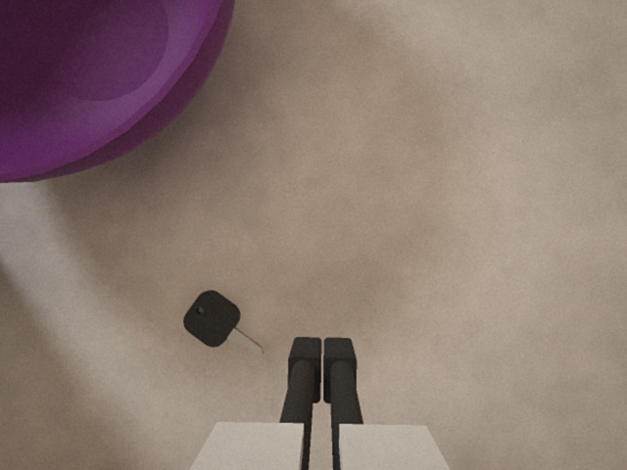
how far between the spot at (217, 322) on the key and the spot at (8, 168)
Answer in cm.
~11.8 cm
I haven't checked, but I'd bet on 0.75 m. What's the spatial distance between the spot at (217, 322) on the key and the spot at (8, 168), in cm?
~11.8 cm
